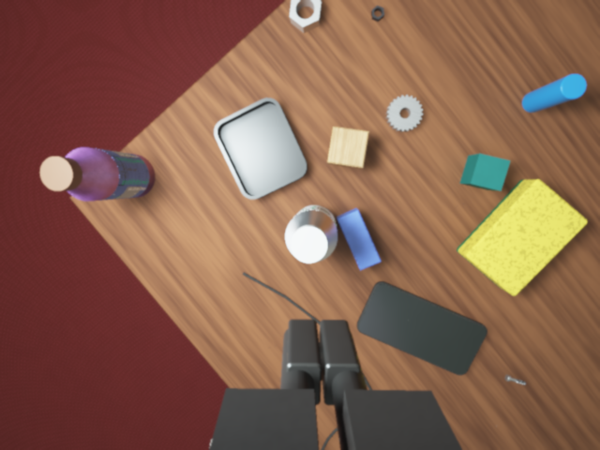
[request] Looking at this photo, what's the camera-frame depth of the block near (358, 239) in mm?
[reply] 403
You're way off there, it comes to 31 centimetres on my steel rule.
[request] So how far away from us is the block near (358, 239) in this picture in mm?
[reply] 310
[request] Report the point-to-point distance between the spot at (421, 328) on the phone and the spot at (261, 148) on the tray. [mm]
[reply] 219
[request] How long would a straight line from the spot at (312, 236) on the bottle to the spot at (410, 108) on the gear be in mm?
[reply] 159
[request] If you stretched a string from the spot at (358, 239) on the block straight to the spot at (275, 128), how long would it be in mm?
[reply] 123
